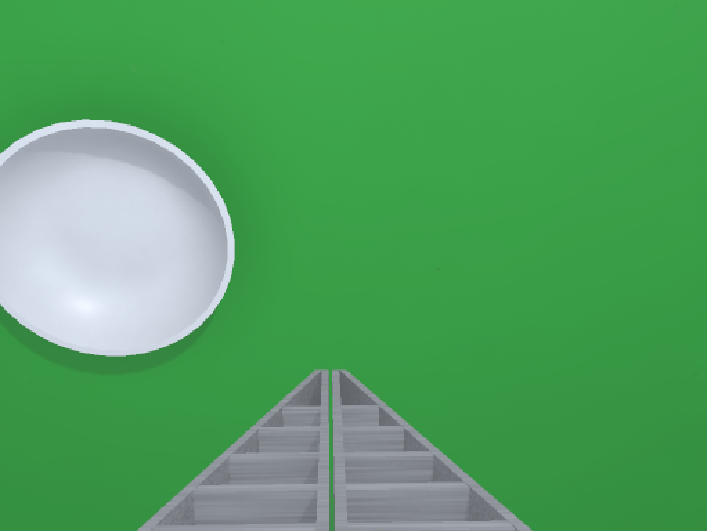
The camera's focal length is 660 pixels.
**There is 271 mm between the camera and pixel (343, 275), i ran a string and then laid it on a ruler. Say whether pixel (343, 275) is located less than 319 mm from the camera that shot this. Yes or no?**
Yes

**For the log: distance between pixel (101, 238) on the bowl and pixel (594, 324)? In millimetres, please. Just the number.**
210

